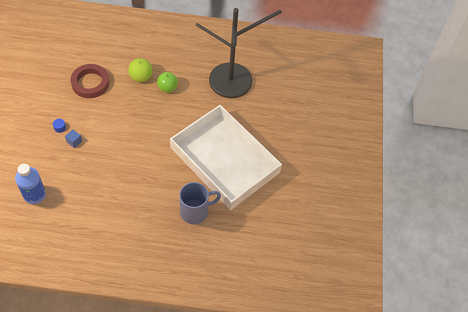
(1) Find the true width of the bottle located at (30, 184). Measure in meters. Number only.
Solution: 0.06
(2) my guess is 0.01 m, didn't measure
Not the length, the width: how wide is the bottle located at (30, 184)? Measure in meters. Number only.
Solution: 0.06
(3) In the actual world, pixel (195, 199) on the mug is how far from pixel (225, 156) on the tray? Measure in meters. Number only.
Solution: 0.16
